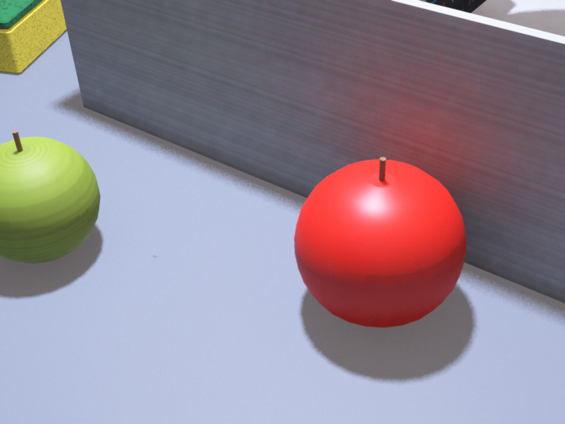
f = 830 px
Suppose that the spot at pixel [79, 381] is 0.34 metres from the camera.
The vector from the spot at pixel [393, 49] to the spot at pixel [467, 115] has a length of 0.04 metres.
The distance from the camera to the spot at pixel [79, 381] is 0.34 metres.
